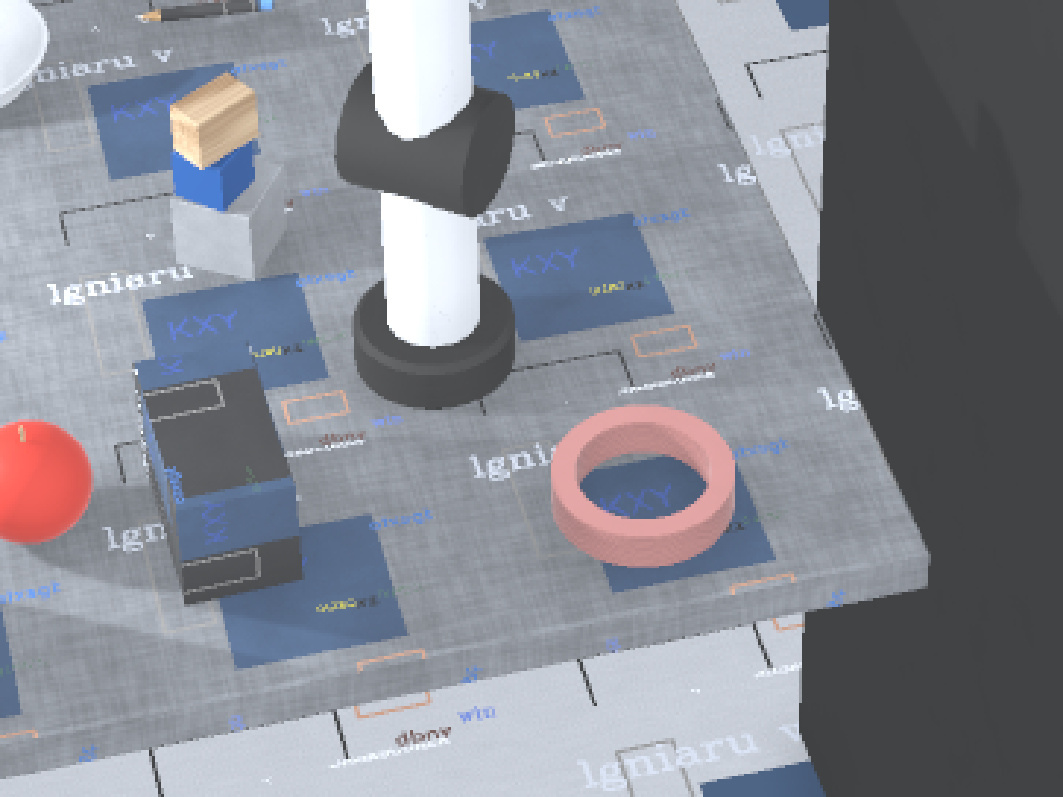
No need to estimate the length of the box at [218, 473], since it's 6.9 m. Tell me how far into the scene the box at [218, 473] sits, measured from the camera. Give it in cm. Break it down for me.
6.9 m can't be right, so I'll go by the picture.
Physical size ≈ 13.7 cm
Edge pixels: (189, 352), (249, 591)
Size in the image = √((249 - 189)² + (591 - 352)²) = 246 px
Focal length ≈ 3790 px
Depth = focal length · physical size / size in the image = 3790 · 13.7 / 246 = 211.1 cm
